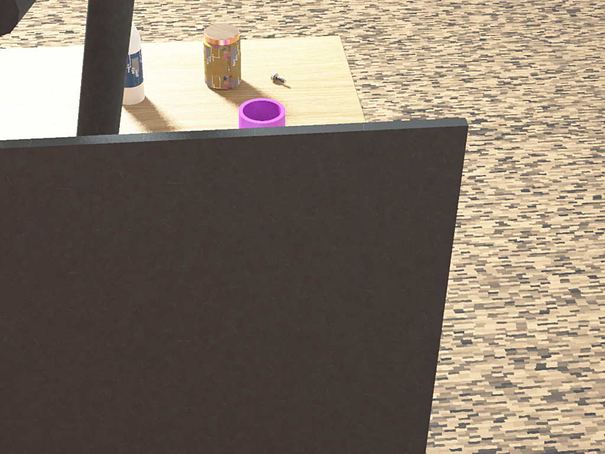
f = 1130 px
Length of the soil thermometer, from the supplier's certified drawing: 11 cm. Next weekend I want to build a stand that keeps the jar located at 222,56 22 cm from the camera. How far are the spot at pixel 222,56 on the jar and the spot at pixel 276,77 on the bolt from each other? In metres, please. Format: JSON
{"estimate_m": 0.14}
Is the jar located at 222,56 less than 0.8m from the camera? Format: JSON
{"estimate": false}
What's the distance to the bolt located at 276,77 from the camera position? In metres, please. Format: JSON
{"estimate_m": 2.38}
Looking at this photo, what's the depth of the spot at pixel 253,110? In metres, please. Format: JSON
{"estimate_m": 2.24}
